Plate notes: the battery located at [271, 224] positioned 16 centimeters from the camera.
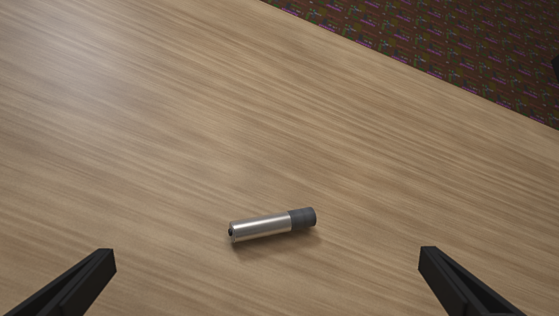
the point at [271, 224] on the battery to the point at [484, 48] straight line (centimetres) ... 194
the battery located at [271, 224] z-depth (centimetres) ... 16
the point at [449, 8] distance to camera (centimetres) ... 182
